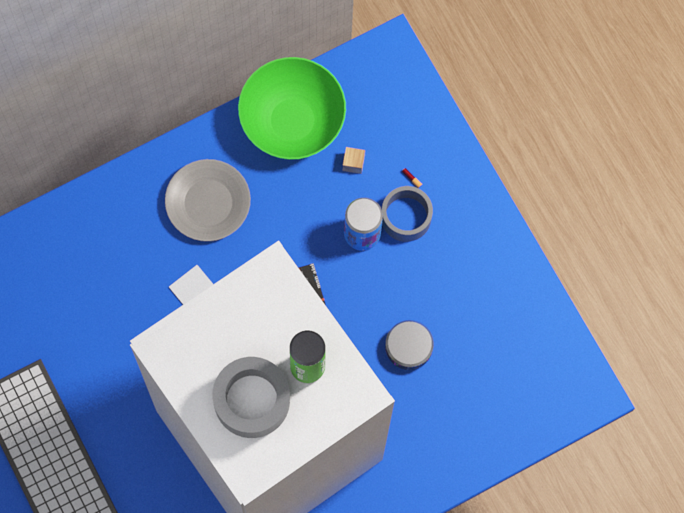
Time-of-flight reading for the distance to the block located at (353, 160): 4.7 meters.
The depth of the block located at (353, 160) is 4.7 meters.
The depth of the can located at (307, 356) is 3.7 meters.
